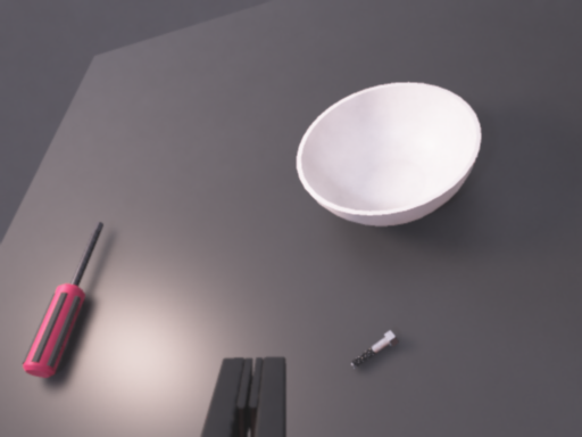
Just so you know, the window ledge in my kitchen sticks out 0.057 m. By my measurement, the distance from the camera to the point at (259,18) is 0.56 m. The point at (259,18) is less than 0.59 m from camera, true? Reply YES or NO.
YES.
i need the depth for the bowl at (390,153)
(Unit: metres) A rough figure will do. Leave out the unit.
0.36
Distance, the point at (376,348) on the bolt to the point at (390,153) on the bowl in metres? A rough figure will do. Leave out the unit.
0.15
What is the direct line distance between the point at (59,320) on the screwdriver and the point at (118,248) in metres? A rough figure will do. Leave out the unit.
0.08
